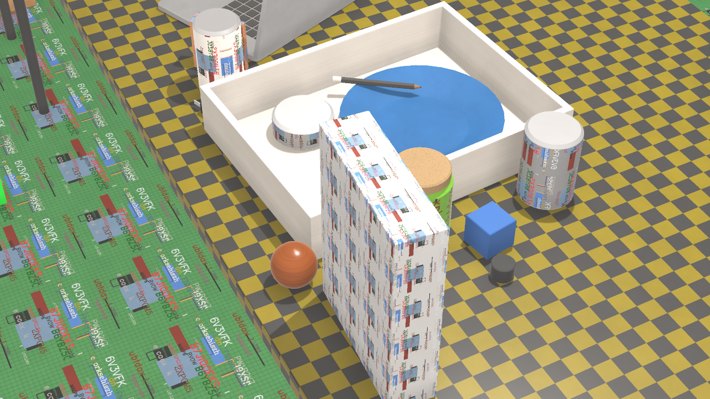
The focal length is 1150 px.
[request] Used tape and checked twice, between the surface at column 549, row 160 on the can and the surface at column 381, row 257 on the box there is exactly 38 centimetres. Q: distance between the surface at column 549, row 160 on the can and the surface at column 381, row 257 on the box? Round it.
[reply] 38 centimetres
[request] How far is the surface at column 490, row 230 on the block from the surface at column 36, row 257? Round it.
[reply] approx. 158 centimetres
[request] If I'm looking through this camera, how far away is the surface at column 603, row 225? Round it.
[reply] approx. 145 centimetres
